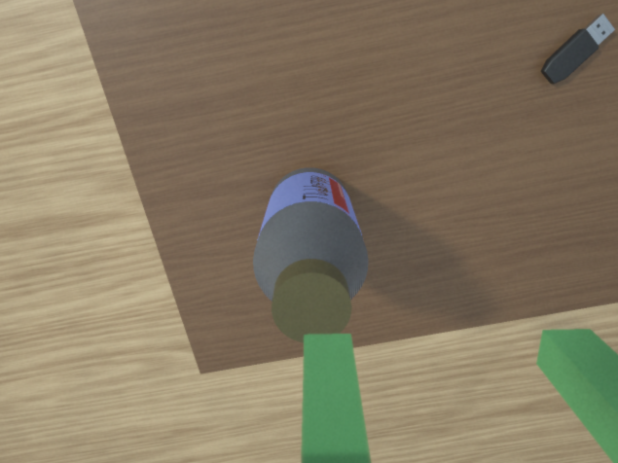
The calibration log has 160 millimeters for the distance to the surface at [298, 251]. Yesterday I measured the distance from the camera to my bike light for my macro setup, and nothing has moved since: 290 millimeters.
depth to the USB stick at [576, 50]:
227 millimeters.
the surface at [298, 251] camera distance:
160 millimeters.
